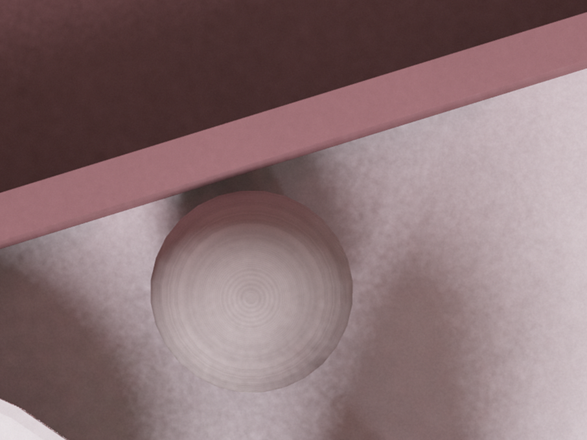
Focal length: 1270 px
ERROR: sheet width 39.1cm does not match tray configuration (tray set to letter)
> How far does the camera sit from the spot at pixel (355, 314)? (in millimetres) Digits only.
363
